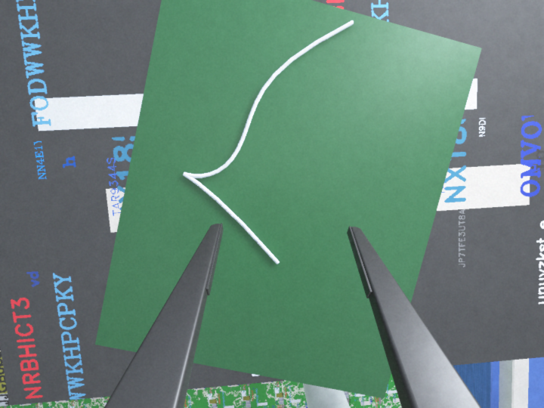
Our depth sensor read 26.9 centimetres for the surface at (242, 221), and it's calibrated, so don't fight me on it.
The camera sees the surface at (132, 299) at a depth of 27 centimetres.
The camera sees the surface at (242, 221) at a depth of 26.9 centimetres.
